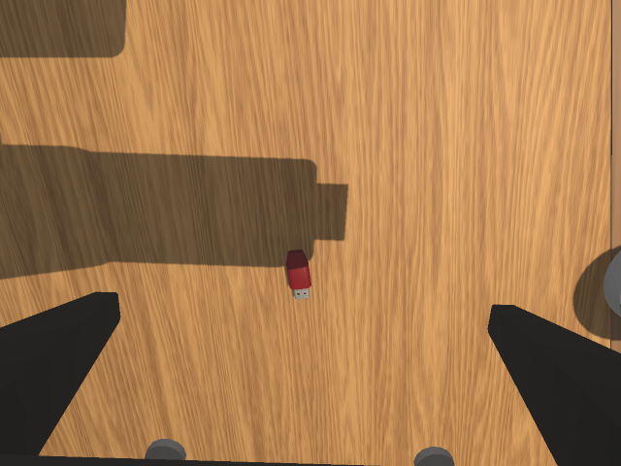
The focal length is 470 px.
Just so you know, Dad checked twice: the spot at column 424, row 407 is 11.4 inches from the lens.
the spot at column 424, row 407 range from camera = 11.4 inches
